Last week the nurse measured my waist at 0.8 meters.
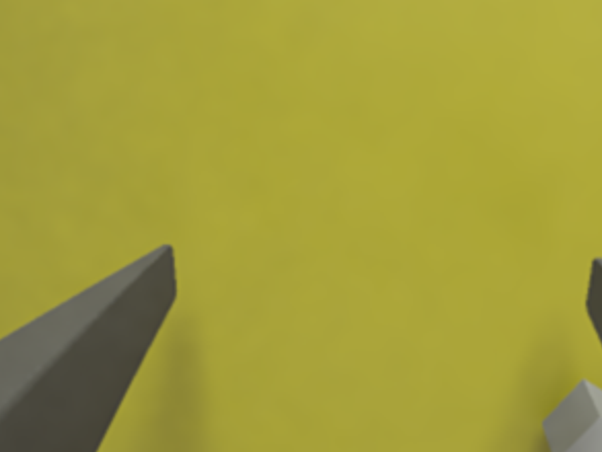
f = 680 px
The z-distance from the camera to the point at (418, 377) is 0.201 meters.
